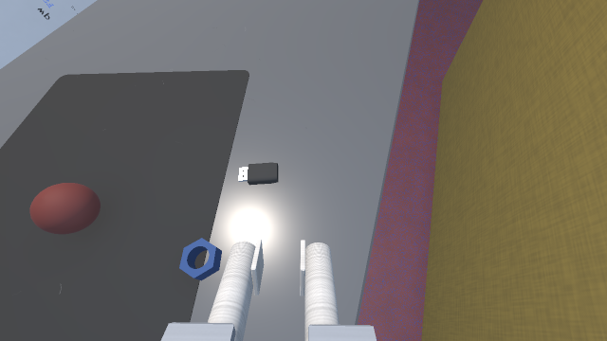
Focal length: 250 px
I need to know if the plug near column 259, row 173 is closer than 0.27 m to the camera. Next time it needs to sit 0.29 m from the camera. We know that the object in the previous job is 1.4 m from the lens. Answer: yes
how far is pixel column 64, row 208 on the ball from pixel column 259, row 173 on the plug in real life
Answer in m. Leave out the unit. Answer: 0.15
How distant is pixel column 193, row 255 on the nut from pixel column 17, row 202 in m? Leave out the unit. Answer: 0.2
